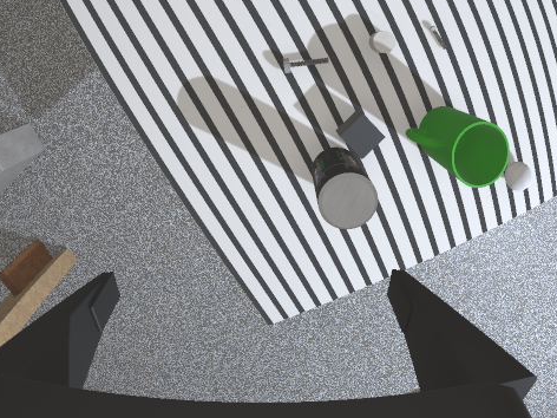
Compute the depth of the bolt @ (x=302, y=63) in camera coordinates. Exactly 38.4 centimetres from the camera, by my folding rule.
38.4 centimetres
